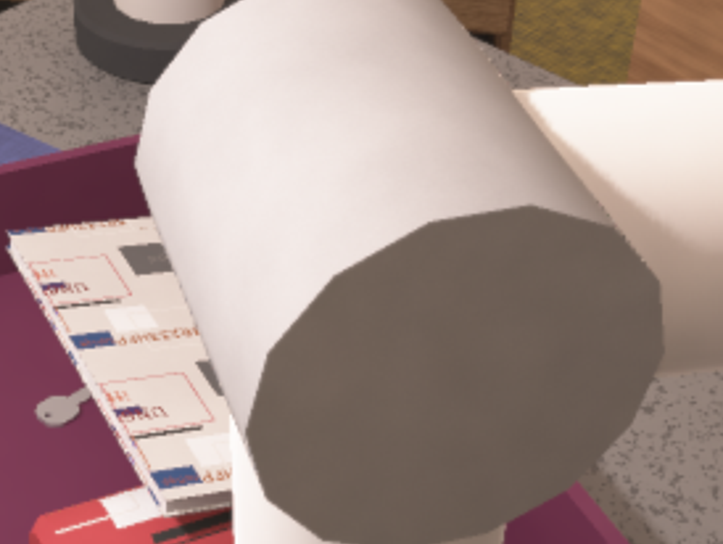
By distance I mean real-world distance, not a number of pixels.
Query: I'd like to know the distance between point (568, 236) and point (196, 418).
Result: 448 mm
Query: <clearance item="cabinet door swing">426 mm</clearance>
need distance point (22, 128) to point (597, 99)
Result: 777 mm
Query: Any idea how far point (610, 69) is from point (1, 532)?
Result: 2199 mm
